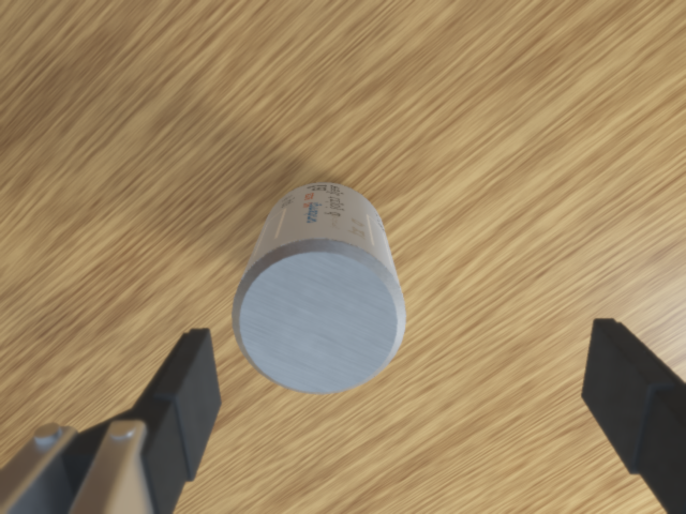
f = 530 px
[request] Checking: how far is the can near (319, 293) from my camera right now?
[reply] 215 millimeters
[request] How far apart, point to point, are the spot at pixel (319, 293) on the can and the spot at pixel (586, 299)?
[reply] 208 millimeters
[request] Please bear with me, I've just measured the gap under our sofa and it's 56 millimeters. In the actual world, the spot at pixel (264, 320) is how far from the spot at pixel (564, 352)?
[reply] 229 millimeters
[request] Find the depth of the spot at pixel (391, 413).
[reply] 370 millimeters
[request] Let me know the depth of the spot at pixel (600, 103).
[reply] 297 millimeters
